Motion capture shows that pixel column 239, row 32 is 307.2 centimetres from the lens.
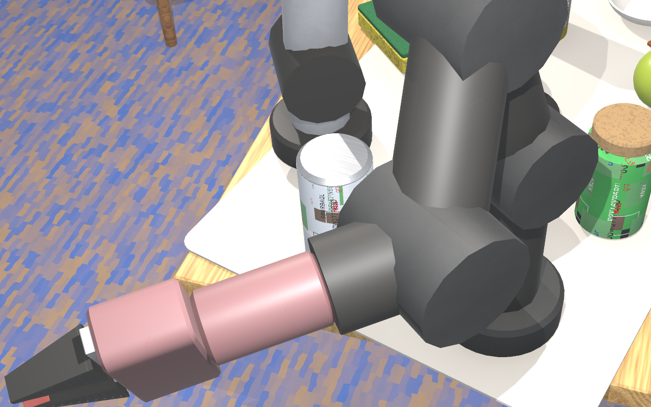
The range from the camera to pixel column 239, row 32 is 307.2 centimetres.
